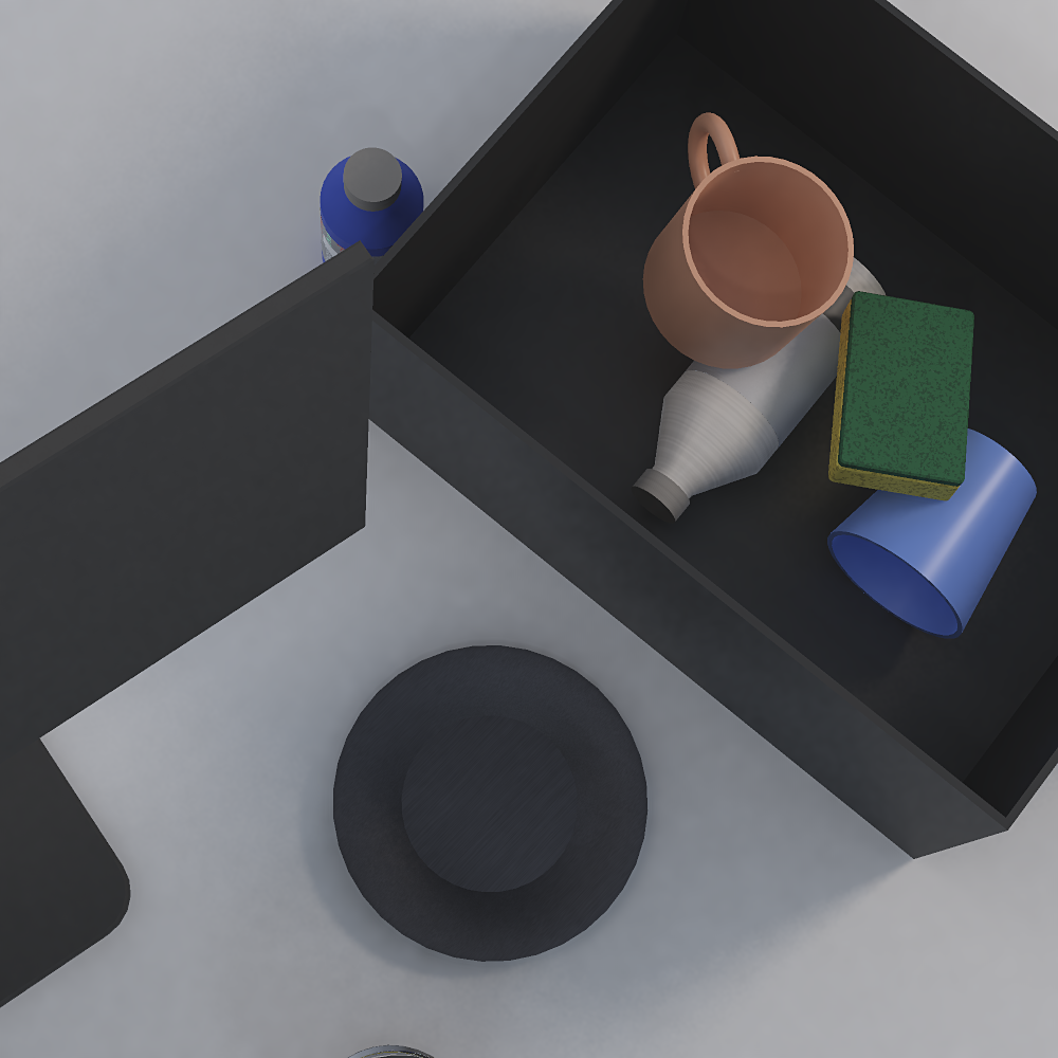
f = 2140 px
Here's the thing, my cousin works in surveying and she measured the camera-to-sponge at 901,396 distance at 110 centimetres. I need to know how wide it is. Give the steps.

Depth ≈ 110.0 cm (your figure)
Edges: (836, 390), (968, 401)
Size in pixels = √((968 - 836)² + (401 - 390)²) = 132 px
Real size = depth · size in pixels / focal length = 110.0 · 132 / 2140 = 6.8 cm
